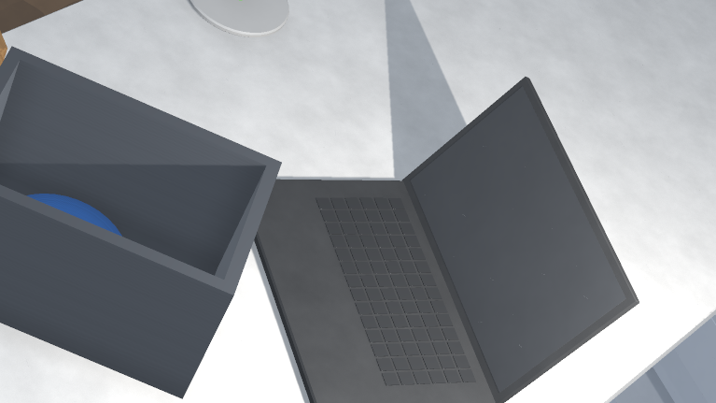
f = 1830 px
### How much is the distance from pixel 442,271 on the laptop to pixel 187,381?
0.39 m

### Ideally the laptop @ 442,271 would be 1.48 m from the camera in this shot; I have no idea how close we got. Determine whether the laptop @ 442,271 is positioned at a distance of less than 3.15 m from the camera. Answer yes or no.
yes

